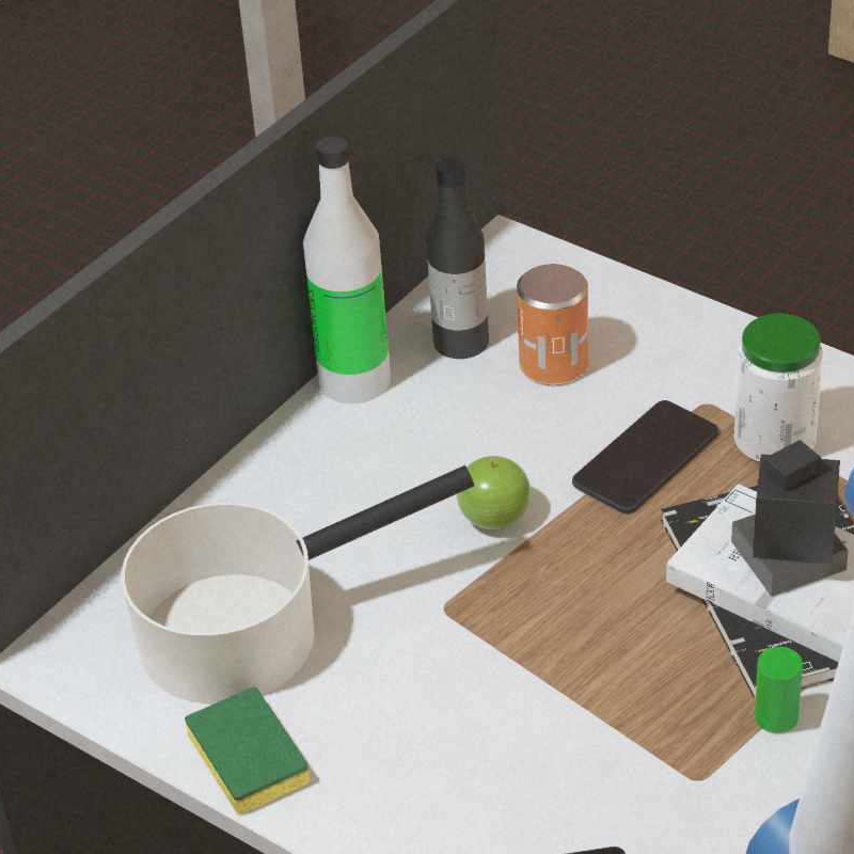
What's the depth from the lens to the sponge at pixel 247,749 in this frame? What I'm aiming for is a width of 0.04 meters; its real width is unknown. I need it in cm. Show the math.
Actual size: about 7.5 cm
Opposite edges: (211, 772), (283, 727)
Size in pixels = sqrt((283 - 211)^2 + (772 - 727)^2) = 85 px
Focal length: about 2350 px
Distance = focal length * actual size / size in pixels = 2350 * 7.5 / 85 = 207.4 cm
